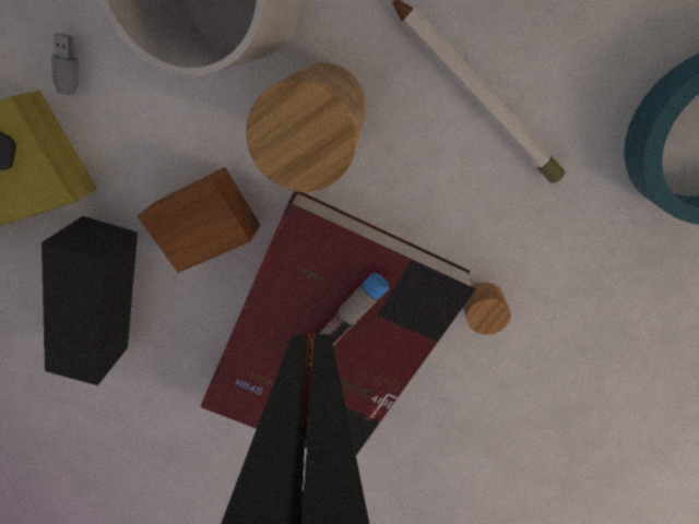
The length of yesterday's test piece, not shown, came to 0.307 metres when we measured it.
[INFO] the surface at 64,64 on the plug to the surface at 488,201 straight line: 0.265 metres
